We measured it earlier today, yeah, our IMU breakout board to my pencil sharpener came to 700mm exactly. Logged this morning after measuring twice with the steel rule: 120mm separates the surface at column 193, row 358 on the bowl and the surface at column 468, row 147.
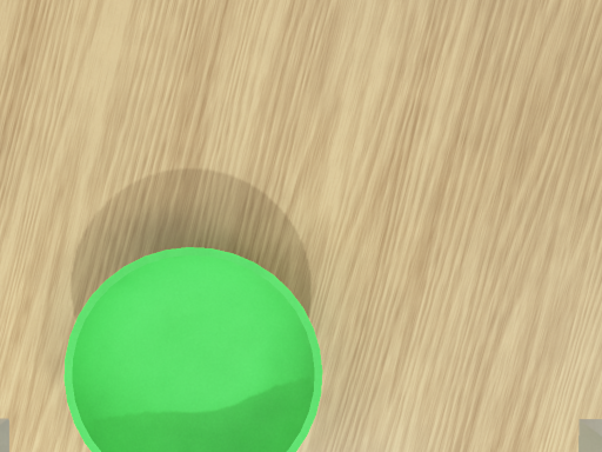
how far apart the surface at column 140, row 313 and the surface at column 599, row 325 Approximately 160mm
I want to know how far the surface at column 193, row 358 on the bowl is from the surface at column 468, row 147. 120mm
